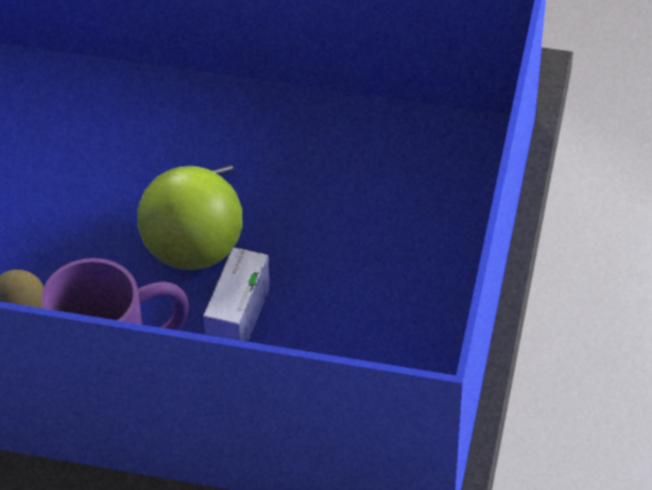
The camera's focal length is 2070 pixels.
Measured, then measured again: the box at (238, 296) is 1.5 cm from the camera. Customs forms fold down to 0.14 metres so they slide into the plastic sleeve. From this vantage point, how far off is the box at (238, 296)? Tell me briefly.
That 1.5 cm doesn't fit this picture. I'd estimate 1.52 metres.
